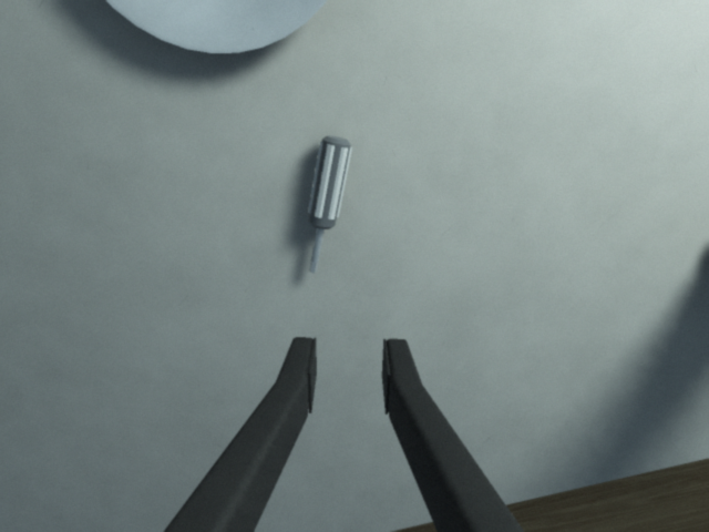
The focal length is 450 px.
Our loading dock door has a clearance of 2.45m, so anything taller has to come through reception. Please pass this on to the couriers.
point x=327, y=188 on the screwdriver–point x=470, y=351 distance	0.22m.
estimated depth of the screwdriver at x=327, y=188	0.35m.
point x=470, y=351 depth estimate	0.44m.
